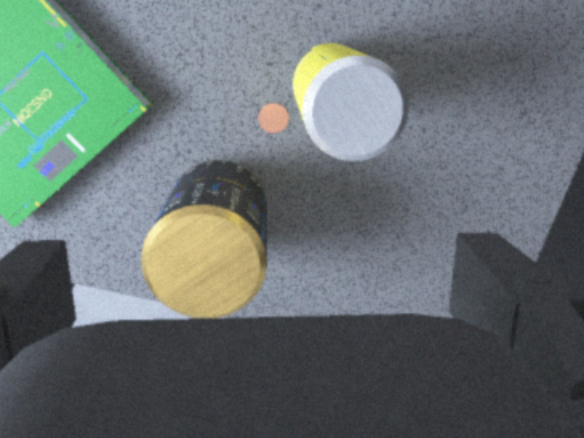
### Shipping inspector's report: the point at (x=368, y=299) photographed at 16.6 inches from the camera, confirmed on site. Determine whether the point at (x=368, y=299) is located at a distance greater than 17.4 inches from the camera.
No.

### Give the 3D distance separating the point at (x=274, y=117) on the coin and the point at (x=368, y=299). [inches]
6.2 inches.

